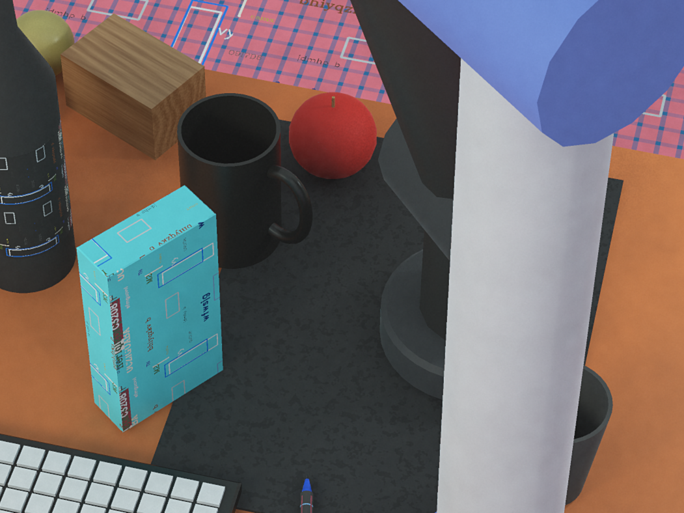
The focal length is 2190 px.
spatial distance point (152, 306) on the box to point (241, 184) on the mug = 0.15 m.
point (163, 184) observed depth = 1.76 m.
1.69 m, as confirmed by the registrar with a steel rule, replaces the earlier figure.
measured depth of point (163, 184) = 1.69 m.
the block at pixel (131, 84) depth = 1.68 m.
